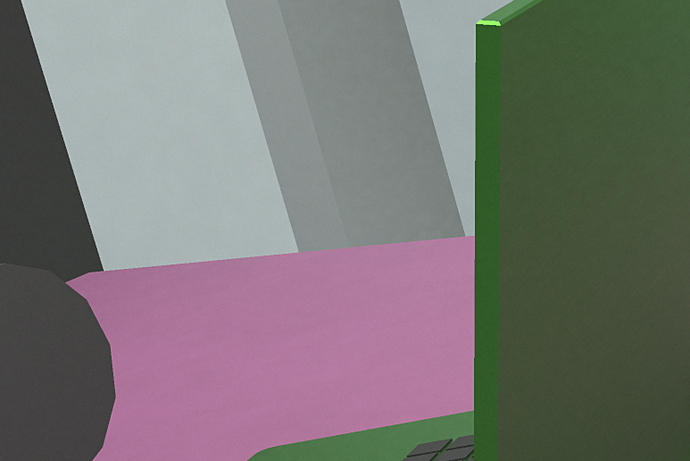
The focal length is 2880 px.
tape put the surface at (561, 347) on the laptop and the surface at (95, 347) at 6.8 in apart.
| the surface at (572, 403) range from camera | 38.5 in. |
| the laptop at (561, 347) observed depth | 37.7 in. |
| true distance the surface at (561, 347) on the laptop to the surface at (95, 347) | 6.8 in. |
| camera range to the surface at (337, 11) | 108.1 in. |
